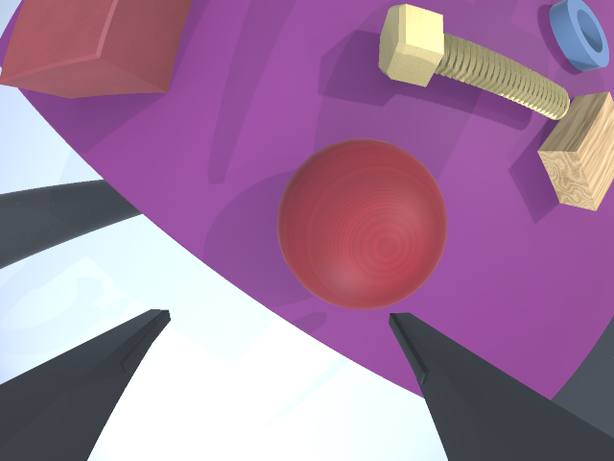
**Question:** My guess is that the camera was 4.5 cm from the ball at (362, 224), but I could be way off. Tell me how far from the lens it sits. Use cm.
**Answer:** Close to 6.4 cm.

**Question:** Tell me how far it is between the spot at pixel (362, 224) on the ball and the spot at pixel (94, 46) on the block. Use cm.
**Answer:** Estimated: 9.4 cm.

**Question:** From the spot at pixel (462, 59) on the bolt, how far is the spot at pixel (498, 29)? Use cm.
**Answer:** It's about 6.4 cm.

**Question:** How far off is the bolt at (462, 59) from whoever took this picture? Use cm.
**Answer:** Looks like 8.4 cm.

